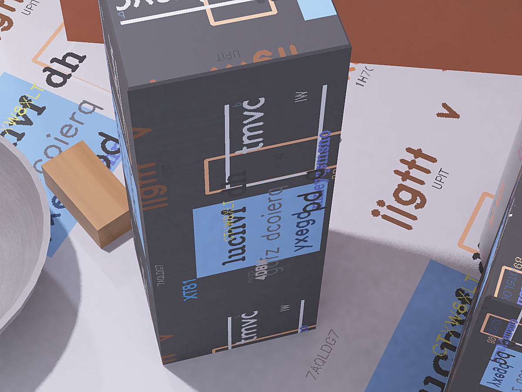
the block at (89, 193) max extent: 0.049 meters
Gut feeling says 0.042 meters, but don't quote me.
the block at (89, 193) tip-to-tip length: 0.049 meters
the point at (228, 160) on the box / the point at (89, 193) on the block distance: 0.161 meters
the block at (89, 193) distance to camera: 0.521 meters
